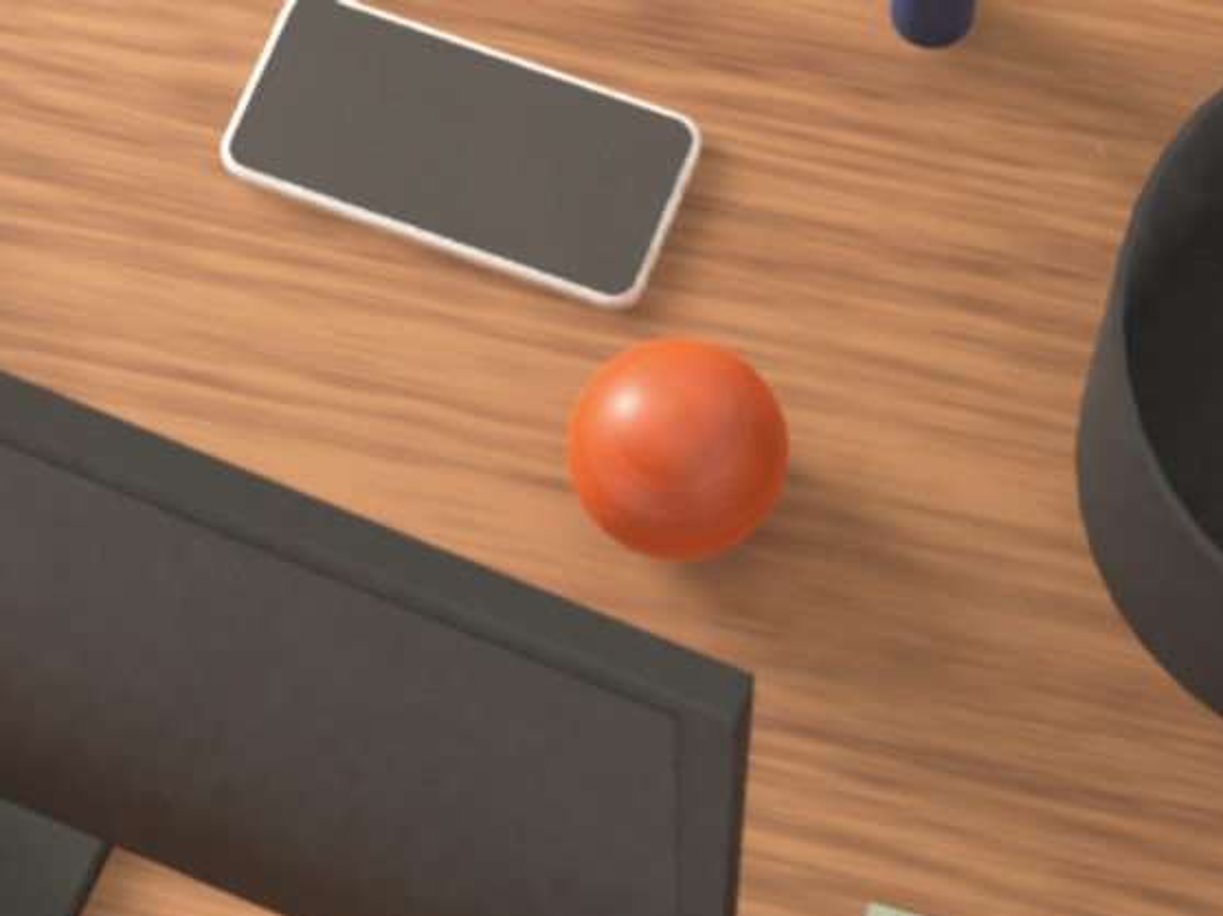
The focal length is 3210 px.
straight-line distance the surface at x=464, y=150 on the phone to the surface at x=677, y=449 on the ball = 0.15 metres
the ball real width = 0.066 metres
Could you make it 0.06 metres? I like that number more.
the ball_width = 0.066 metres
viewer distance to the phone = 1.022 metres
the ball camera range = 0.931 metres
